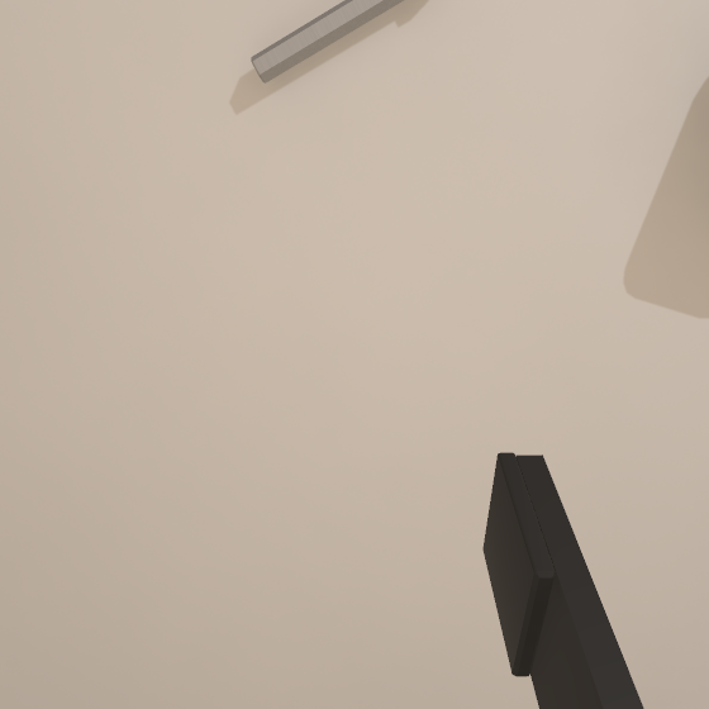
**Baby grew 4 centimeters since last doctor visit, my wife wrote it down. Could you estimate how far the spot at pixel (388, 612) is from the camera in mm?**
The depth is 225 millimetres.

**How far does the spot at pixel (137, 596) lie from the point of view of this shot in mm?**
Its depth is about 228 millimetres.

